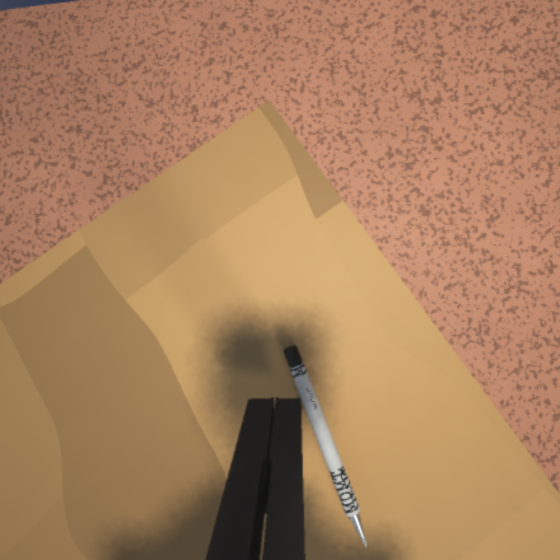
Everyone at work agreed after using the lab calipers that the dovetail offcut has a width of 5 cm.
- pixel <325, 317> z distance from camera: 15 cm
